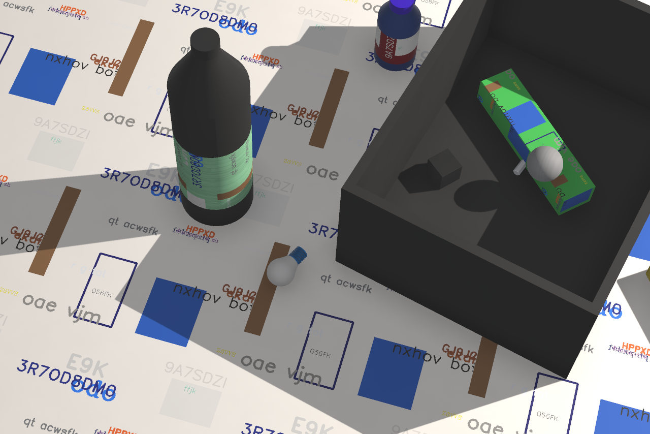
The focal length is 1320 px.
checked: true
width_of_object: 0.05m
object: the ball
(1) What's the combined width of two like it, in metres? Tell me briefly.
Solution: That would be 0.1 metres.
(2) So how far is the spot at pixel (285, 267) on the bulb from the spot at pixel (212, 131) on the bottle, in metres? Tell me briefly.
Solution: Straight line: 0.25 metres.
